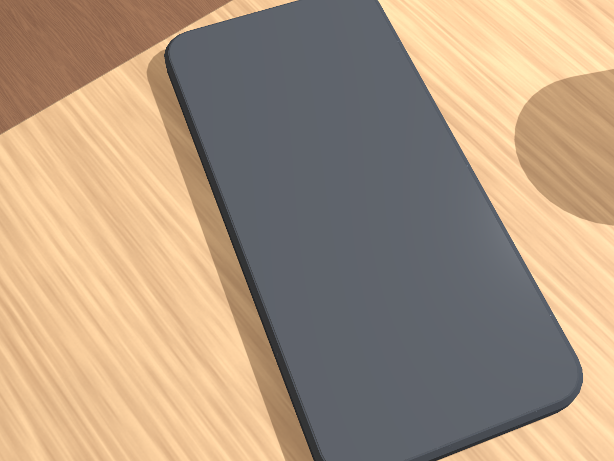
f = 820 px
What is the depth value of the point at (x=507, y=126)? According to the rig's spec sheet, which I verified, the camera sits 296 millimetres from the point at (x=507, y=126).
296 millimetres.
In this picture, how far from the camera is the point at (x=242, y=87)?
Depth: 292 millimetres.
